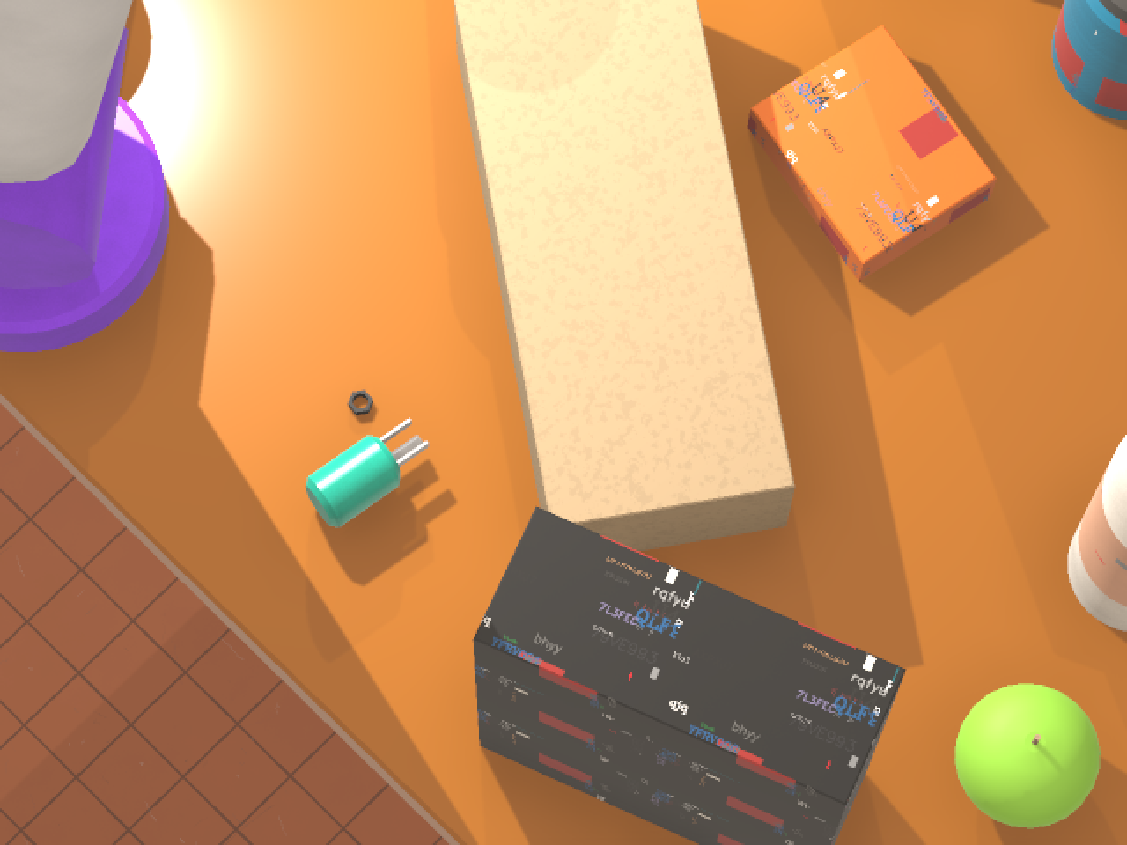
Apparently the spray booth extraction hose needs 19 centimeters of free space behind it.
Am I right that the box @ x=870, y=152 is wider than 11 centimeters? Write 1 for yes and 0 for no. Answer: 0
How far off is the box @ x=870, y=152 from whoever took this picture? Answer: 184 centimeters
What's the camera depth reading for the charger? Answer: 179 centimeters
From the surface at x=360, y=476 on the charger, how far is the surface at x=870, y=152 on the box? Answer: 27 centimeters
